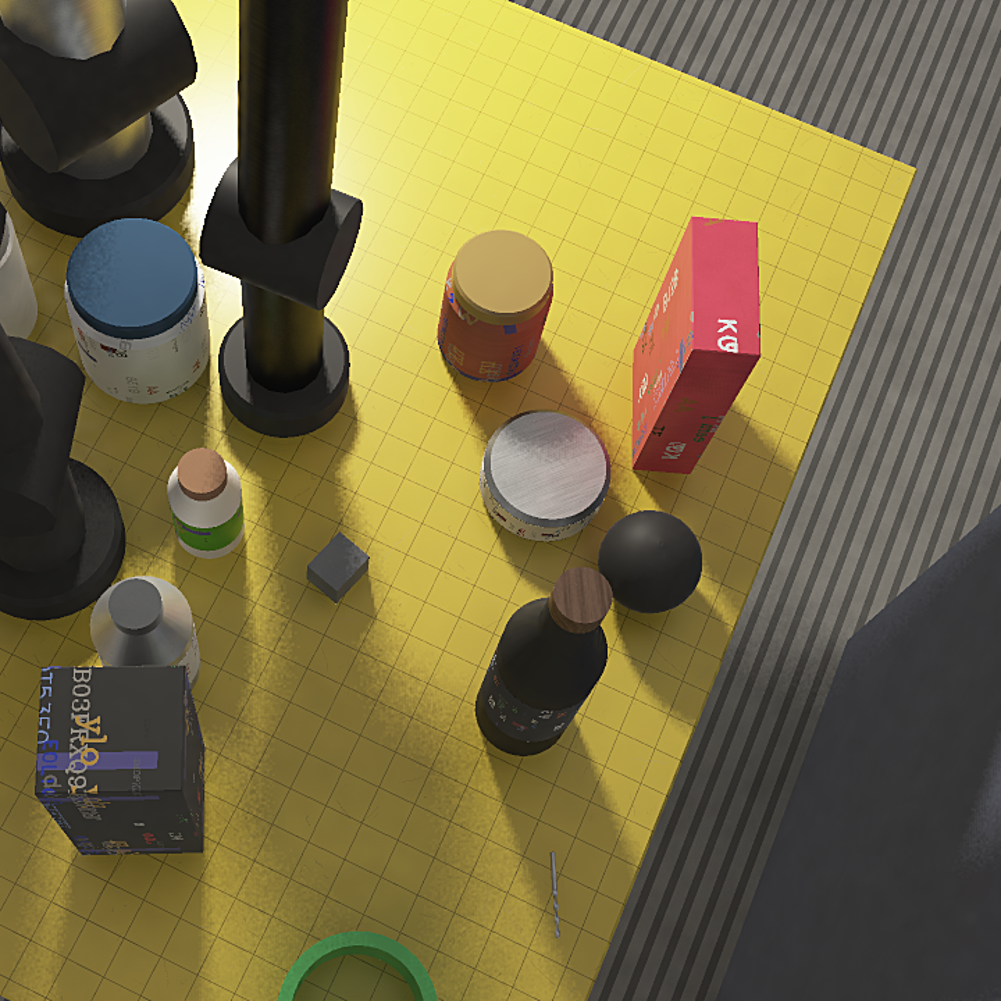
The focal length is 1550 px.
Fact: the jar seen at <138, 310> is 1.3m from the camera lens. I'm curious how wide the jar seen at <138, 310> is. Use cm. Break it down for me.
Depth ≈ 130.0 cm (given)
Opposite edges: (73, 324), (205, 297)
Span in pixels = sqrt((205 - 73)^2 + (324 - 297)^2) = 135 px
Physical span = depth * span in pixels / focal length = 130.0 * 135 / 1550 = 11.3 cm
